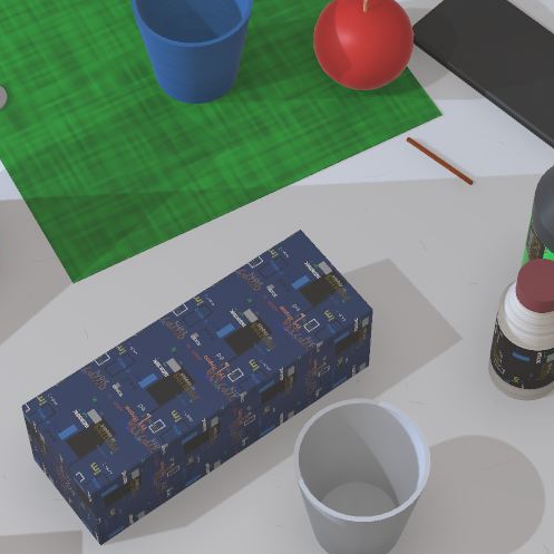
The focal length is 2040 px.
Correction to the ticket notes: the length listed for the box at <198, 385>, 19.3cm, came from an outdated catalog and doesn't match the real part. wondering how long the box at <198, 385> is The longest visible dimension of the box at <198, 385> is 21.3cm.
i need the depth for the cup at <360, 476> The camera depth at the cup at <360, 476> is 123.5cm.
